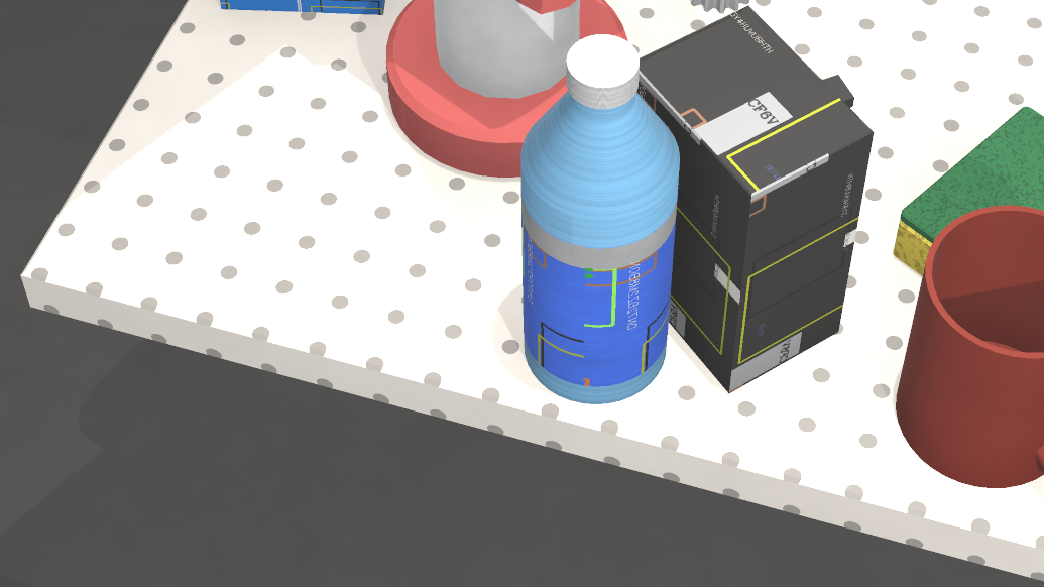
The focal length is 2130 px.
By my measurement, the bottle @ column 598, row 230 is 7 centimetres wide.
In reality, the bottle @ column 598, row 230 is 7 centimetres wide.
